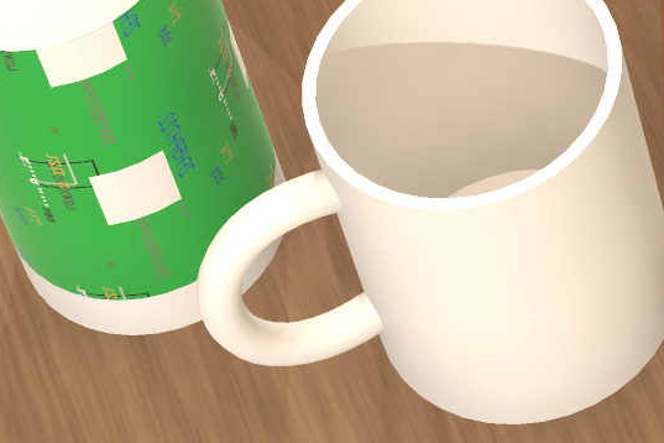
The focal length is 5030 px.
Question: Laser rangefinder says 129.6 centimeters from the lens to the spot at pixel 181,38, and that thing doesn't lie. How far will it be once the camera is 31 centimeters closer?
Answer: 98.6 centimeters

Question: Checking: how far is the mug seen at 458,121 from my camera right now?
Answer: Approx. 135.5 centimeters

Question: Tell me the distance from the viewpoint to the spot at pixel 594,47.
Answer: Approx. 130.4 centimeters

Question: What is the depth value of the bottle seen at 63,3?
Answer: Approx. 125.8 centimeters

